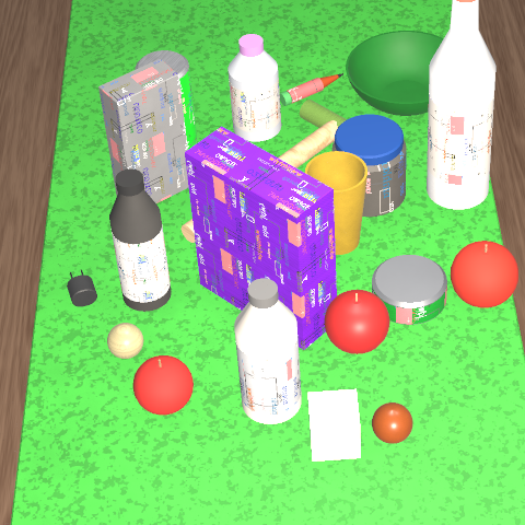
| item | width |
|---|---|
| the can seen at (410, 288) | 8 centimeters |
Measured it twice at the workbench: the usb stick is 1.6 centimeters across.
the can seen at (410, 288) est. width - 8 centimeters.
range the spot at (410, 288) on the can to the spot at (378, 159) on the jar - 16 centimeters.
